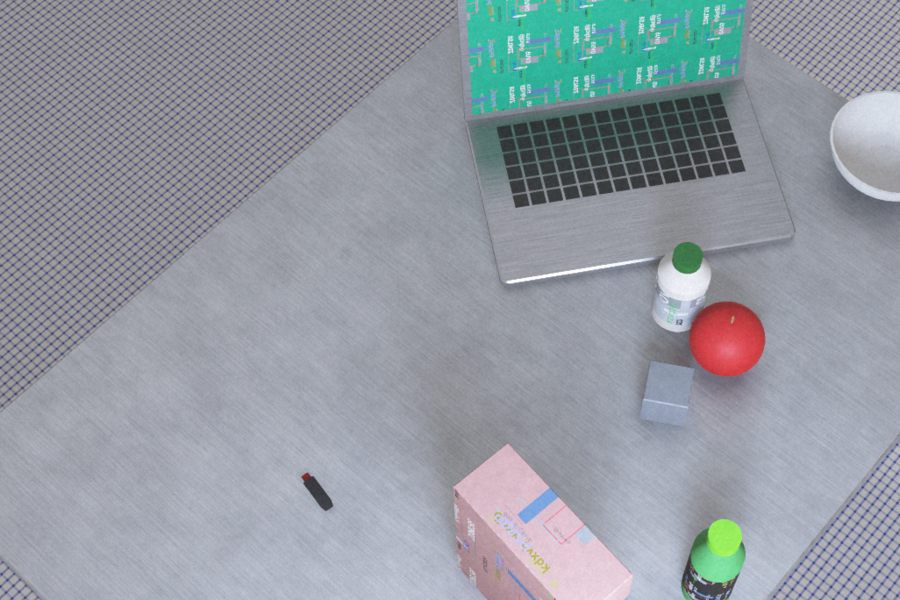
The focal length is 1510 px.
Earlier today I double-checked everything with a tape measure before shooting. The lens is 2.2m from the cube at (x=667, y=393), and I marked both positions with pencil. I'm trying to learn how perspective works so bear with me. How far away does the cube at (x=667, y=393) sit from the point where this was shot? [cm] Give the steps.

Depth ≈ 220.0 cm (given)
Answer: 220.0 cm
